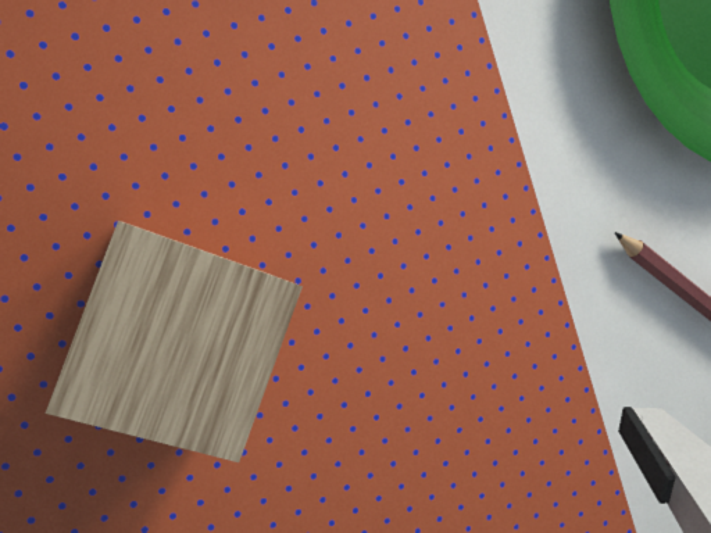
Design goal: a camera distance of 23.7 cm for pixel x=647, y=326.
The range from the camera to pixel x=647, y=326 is 31.8 cm.
